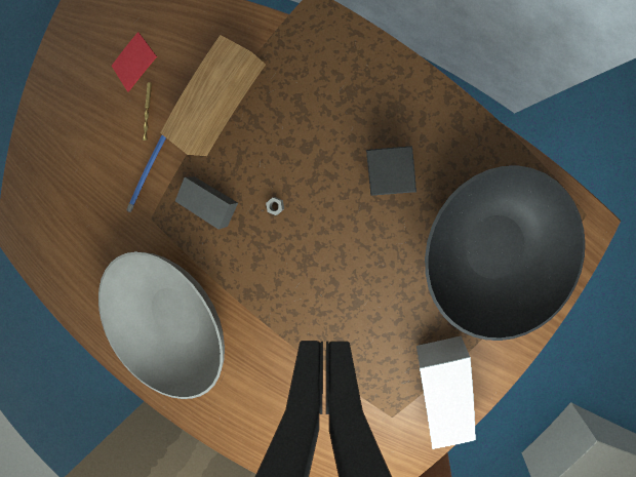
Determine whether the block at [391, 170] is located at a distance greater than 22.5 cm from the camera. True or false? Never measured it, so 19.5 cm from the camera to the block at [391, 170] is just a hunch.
True
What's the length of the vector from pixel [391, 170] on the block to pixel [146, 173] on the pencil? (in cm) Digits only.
29
